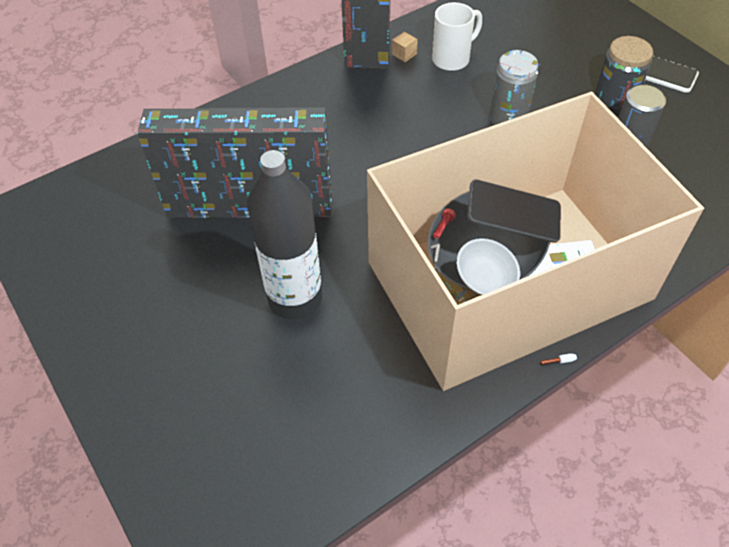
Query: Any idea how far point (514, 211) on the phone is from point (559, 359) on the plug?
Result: 23.9 centimetres
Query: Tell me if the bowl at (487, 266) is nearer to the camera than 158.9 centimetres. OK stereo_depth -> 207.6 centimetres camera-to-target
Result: Nope
